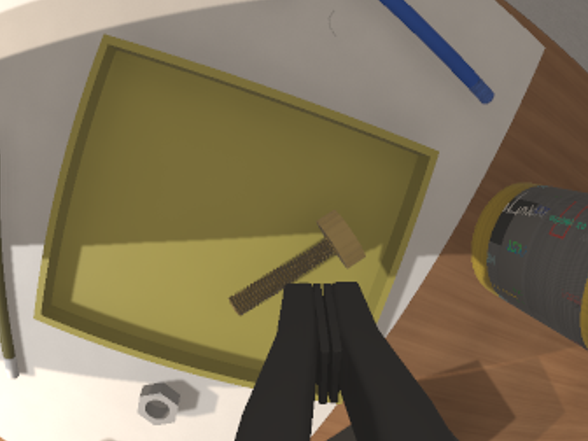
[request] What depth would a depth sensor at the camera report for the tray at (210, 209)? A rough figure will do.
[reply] 0.17 m
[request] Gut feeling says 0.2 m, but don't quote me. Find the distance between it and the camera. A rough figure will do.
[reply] 0.17 m
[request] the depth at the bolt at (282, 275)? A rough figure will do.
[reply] 0.17 m
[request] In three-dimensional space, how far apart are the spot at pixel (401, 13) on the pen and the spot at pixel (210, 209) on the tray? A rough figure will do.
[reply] 0.12 m
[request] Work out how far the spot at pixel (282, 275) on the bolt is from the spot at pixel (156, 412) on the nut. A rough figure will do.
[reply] 0.1 m
